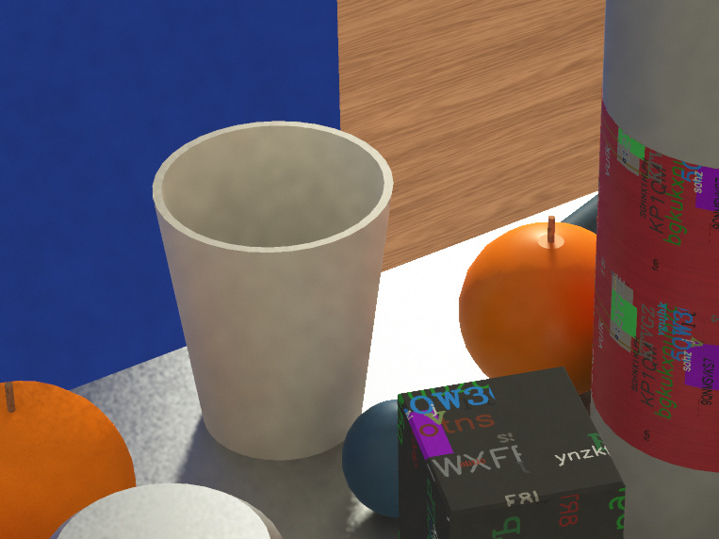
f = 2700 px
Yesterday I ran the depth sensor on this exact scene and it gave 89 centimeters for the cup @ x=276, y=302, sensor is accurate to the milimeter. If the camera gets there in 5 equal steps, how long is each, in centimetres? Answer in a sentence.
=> It works out to 17.8 centimeters.
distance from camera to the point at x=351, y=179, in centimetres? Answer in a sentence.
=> That's 93.6 centimeters.
